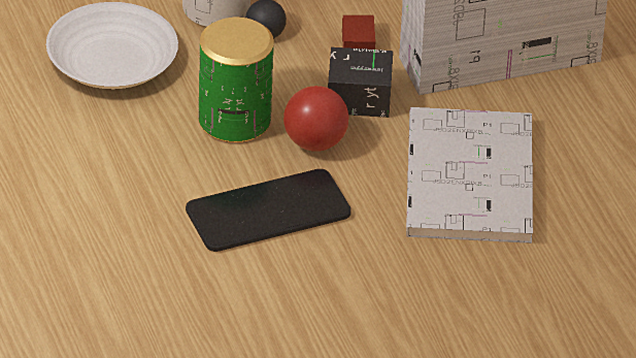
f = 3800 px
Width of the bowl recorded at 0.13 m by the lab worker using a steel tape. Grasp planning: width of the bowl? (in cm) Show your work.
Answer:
Physical size = 13.0 cm (as stated)
No estimate is needed, so the answer is 13.0 cm.
